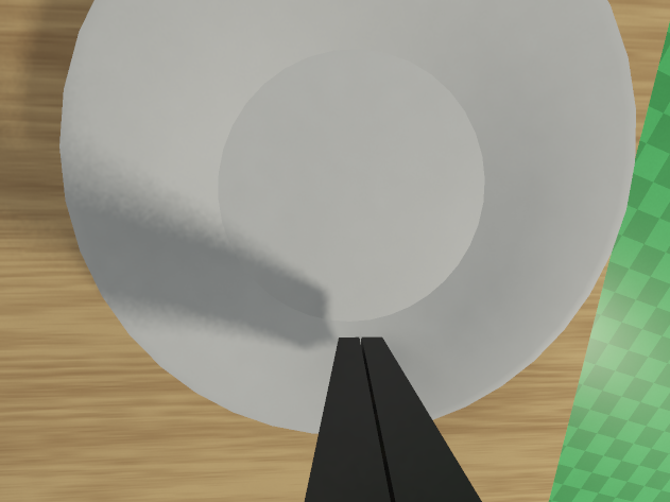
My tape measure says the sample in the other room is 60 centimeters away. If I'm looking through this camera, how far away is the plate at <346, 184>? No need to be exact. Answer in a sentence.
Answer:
The plate at <346, 184> sits 10 centimeters from the camera.
